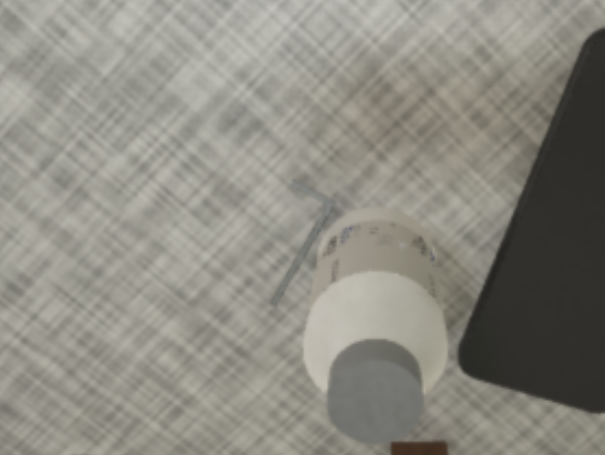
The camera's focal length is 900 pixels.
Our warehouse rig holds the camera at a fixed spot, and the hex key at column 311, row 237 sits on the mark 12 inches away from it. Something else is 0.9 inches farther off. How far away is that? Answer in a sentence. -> Going by the figure you gave, it's 12.9 inches.
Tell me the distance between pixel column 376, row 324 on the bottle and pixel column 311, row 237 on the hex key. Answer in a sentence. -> As the crow flies, pixel column 376, row 324 on the bottle to pixel column 311, row 237 on the hex key is 2.8 inches.
